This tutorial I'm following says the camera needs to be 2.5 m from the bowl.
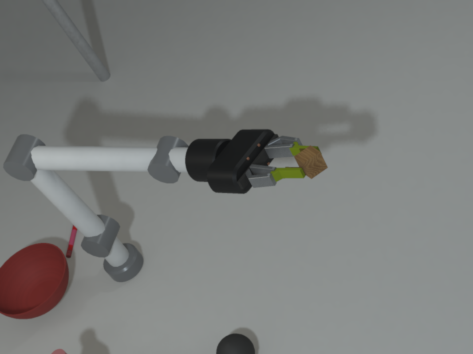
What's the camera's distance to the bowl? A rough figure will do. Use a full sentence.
Measured from the camera, the bowl is 2.2 m away.

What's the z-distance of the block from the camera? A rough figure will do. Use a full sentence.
The distance from the camera to the block is 1.7 m.

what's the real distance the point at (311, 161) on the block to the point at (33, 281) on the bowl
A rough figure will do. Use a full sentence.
The segment joining the point at (311, 161) on the block and the point at (33, 281) on the bowl has a length of 0.8 m.

